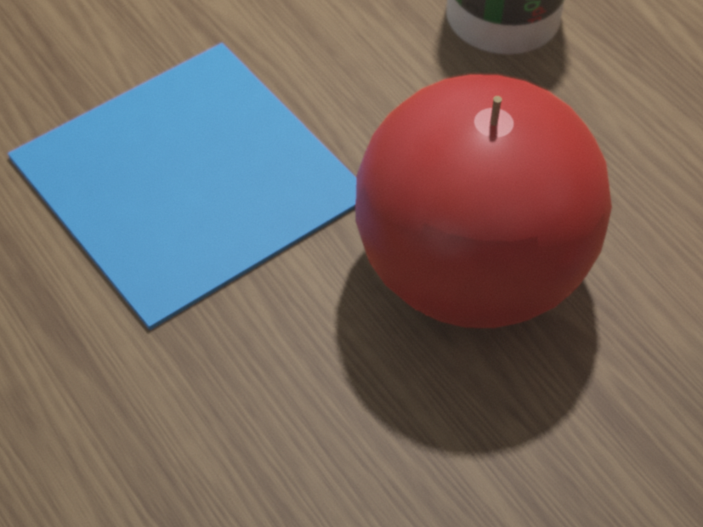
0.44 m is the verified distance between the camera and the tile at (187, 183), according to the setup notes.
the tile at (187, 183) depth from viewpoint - 0.44 m.
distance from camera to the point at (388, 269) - 0.38 m.
